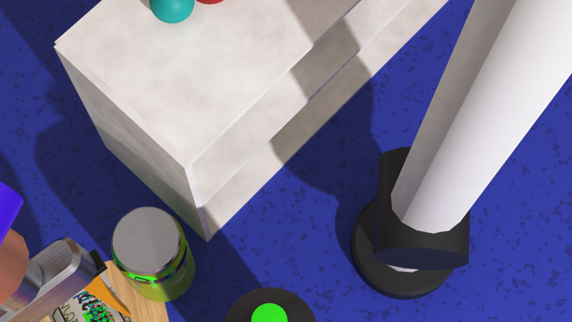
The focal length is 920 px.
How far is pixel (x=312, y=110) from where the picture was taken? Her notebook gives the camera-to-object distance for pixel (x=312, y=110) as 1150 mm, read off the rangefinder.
1150 mm
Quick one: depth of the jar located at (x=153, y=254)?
945 mm
